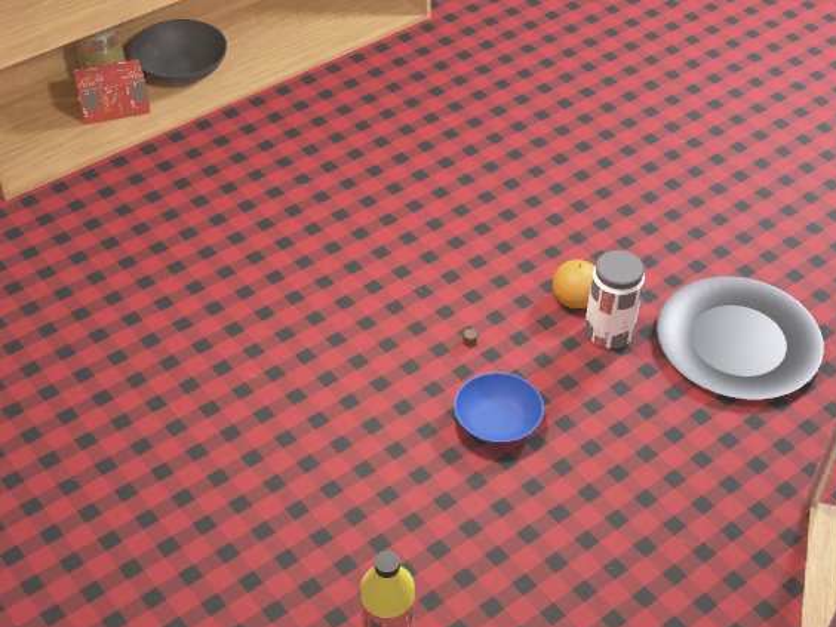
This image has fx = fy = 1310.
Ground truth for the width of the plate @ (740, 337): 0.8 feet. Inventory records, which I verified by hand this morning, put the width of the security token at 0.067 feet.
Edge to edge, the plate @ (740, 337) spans 0.8 feet.
